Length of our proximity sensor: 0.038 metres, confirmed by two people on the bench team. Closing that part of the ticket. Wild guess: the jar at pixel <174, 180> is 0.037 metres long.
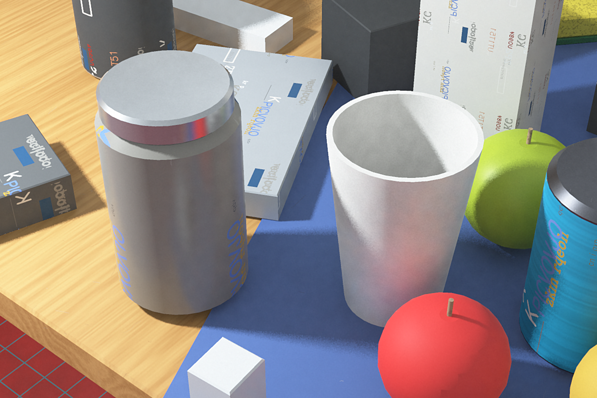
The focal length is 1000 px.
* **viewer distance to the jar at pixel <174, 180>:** 0.502 metres
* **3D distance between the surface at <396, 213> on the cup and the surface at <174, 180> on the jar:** 0.112 metres
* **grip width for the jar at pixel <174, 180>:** 0.073 metres
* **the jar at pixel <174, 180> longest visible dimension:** 0.146 metres
